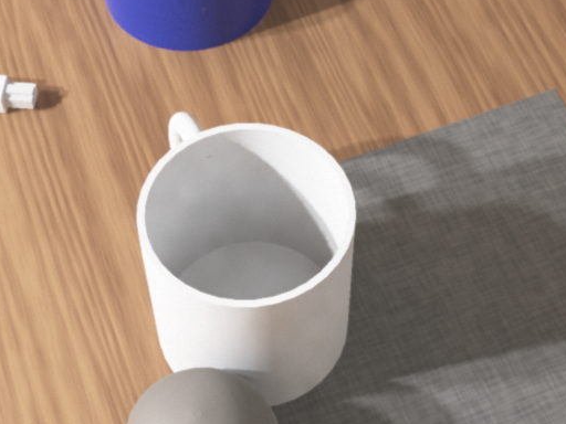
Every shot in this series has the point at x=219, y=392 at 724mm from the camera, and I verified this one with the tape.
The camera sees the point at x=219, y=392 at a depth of 724mm.
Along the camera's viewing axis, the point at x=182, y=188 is 789mm out.
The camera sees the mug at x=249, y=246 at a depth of 872mm.
